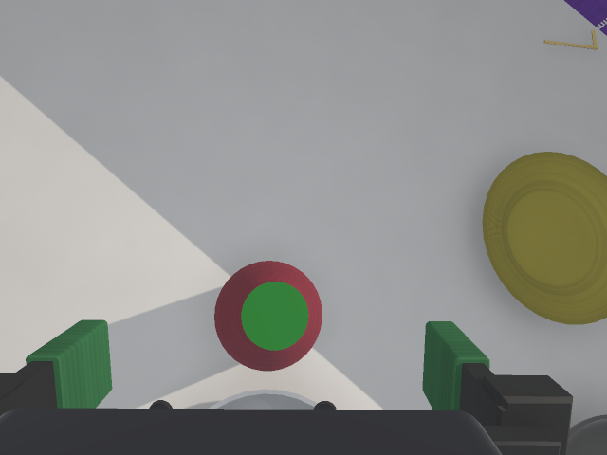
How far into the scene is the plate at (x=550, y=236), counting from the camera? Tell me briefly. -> It's 35.6 cm away.
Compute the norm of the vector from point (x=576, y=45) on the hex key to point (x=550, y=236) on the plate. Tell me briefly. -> 21.3 cm or so.
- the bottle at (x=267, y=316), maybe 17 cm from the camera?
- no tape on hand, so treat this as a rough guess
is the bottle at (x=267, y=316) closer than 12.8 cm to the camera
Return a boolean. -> False
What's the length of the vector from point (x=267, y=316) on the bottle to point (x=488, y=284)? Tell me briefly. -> The distance is about 24.4 cm.
